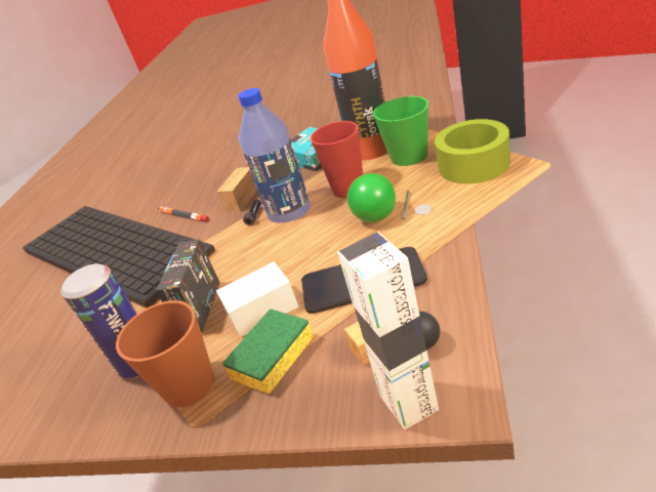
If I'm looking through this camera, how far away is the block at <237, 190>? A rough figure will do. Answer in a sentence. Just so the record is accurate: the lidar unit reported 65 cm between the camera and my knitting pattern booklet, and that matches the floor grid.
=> Its depth is about 87 cm.
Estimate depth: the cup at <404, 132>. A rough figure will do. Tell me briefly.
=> 82 cm.
